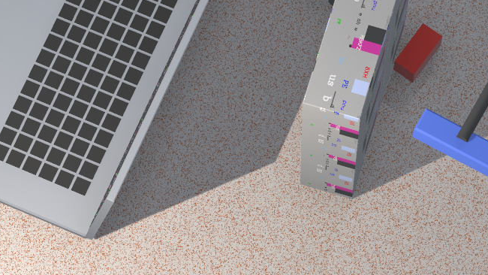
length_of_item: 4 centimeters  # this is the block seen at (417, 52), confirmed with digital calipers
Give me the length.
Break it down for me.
Actual size = 4.0 cm, as given
So the length is 4.0 cm.
